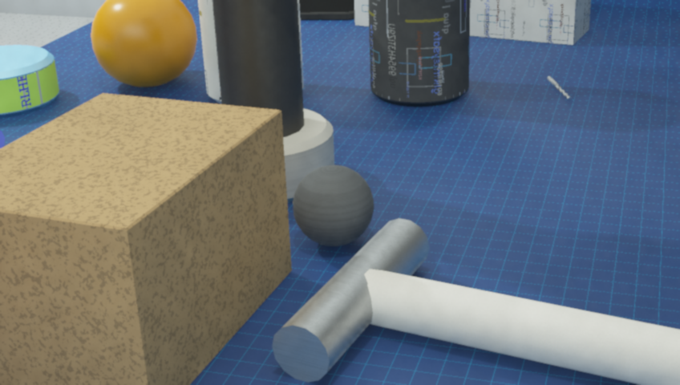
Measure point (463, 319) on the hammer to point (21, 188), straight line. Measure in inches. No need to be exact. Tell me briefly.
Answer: Point (463, 319) on the hammer and point (21, 188) are 7 inches apart.
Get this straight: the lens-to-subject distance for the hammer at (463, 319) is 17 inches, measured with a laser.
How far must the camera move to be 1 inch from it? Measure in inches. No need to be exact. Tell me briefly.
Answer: Going by the figure you gave, it's 16 inches.
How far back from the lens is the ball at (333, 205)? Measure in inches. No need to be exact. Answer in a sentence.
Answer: Relative to the camera, the ball at (333, 205) sits at a depth of 20 inches.
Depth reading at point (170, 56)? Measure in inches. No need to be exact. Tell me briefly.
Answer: Point (170, 56) has a depth from the camera of 31 inches.
